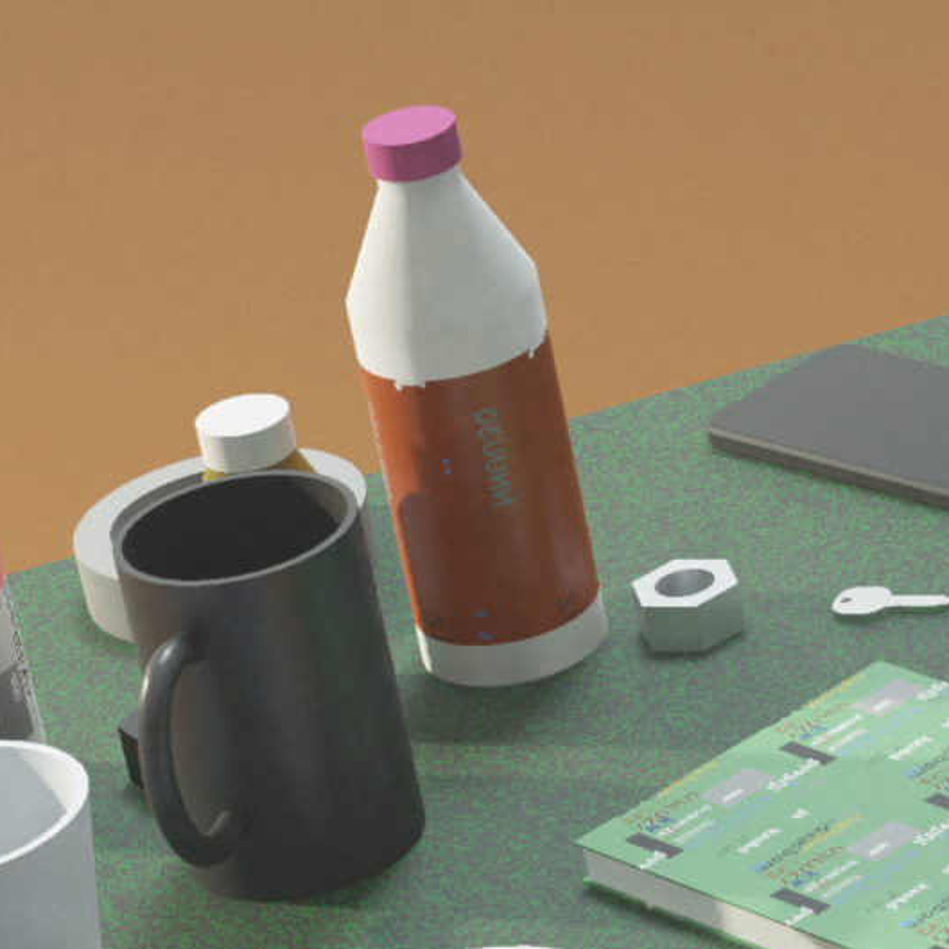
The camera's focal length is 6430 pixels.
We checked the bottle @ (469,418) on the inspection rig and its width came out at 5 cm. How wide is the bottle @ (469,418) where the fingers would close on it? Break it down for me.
Actual size ≈ 5.0 cm, as given
So the width is 5.0 cm.
